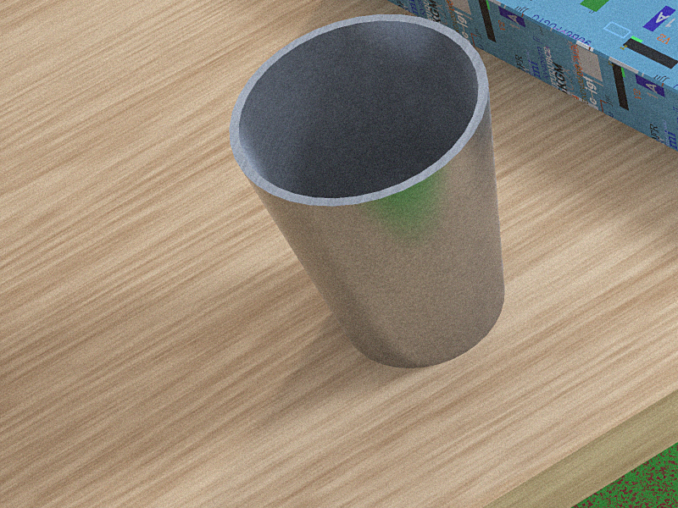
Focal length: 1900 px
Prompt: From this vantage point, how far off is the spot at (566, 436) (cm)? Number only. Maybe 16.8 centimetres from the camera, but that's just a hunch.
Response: 58.6

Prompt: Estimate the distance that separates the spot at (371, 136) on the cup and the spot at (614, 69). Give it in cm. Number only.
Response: 9

